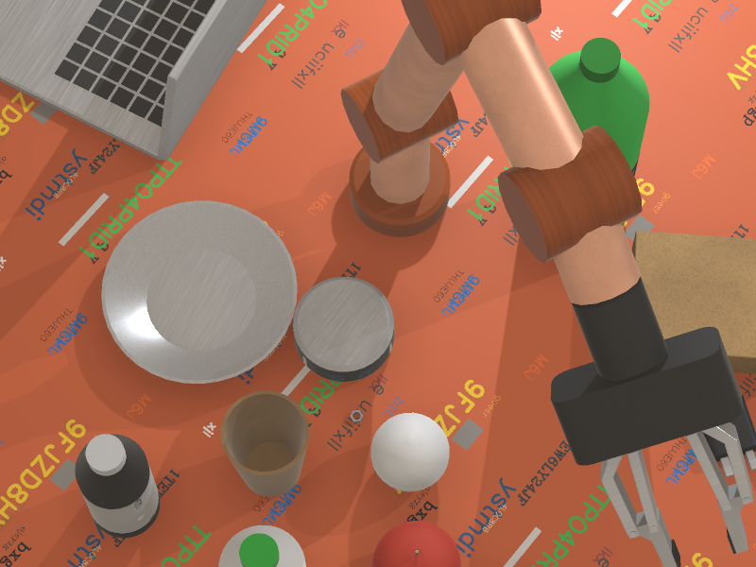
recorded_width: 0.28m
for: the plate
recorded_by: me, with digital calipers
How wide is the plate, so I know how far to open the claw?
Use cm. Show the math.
True size ≈ 28.0 cm, as given
Answer: 28.0 cm
